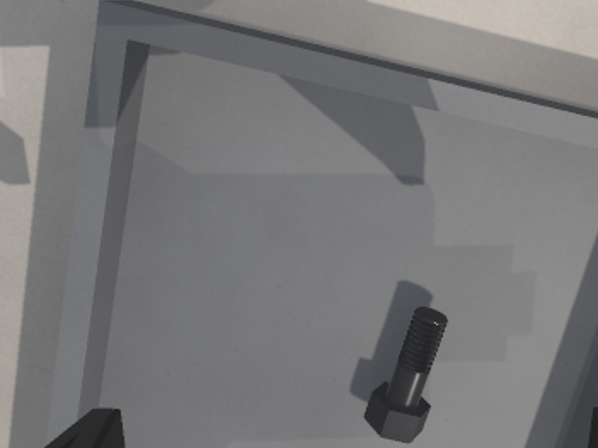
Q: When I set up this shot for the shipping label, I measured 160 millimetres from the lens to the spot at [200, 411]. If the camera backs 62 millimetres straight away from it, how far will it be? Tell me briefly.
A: That comes to 222 millimetres.
